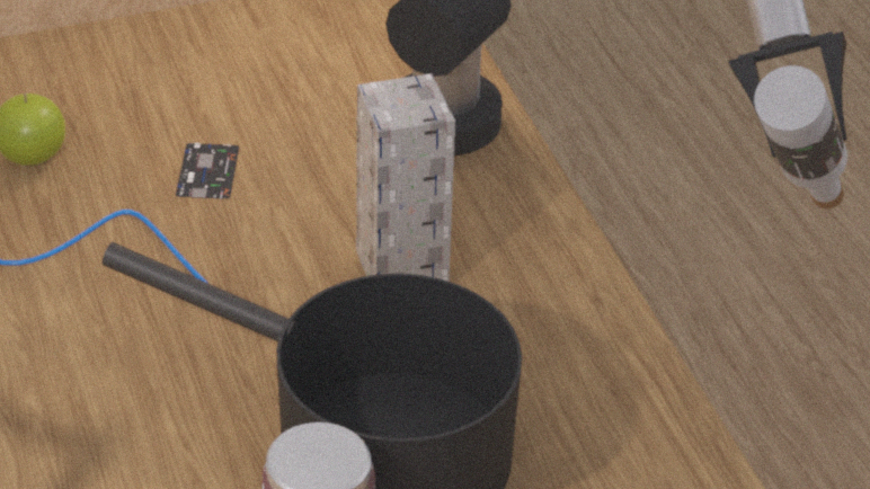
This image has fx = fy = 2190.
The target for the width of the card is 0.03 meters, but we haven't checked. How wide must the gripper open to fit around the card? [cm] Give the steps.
Distance ≈ 216.7 cm
Endpoints: (180, 169), (233, 172)
Apparent span = sqrt((233 - 180)^2 + (172 - 169)^2) = 53 px
Real span = distance * apparent span / focal length = 216.7 * 53 / 2190 = 5.2 cm
